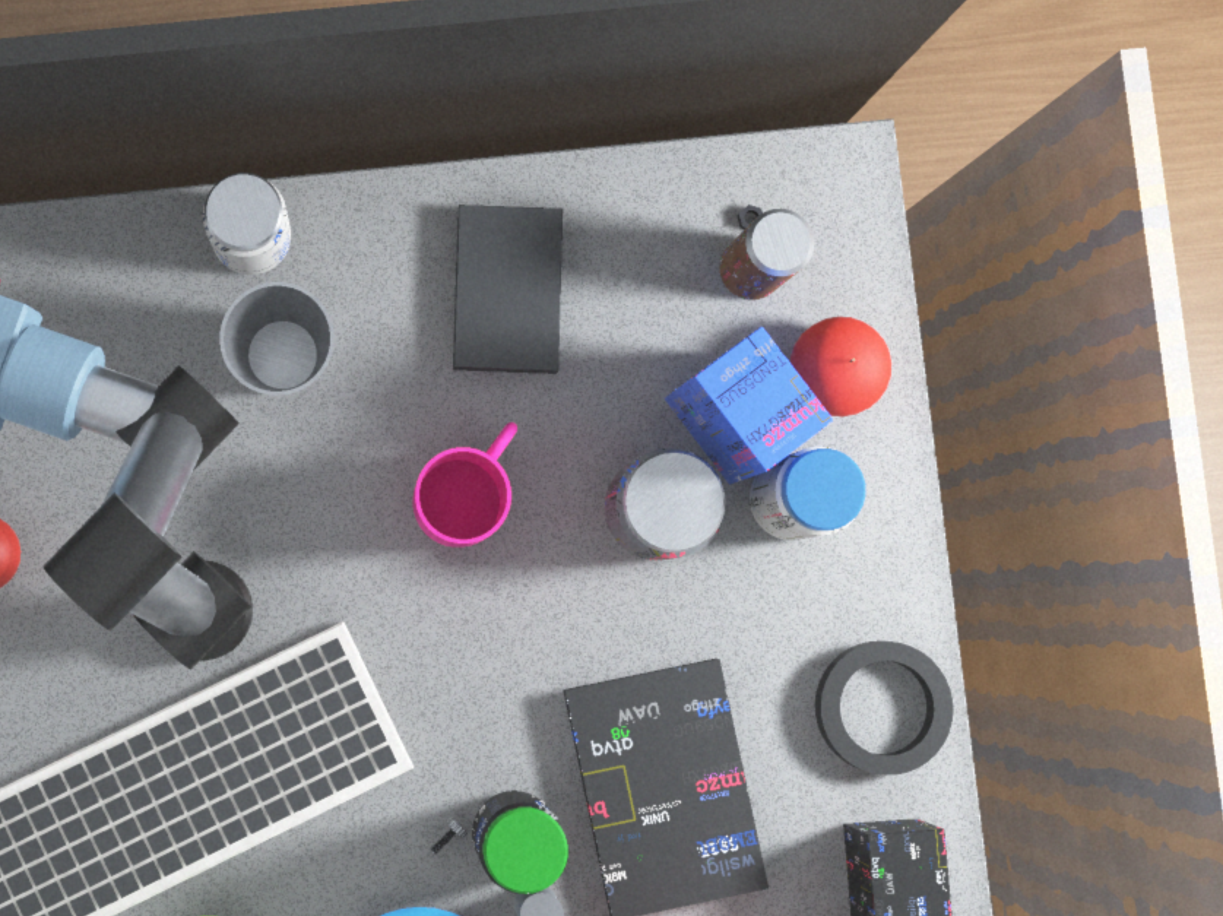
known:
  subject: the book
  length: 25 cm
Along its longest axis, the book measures 25 cm.
